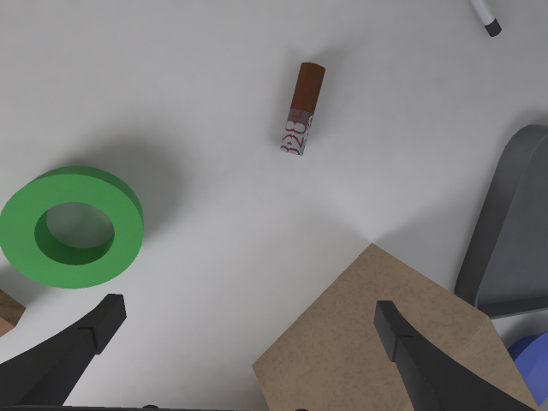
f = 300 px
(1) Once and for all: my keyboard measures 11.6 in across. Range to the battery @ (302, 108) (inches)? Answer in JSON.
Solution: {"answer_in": 6.7}
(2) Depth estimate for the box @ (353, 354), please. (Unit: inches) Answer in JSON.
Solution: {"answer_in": 7.5}
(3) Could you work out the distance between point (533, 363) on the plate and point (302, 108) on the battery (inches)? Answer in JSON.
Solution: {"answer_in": 19.8}
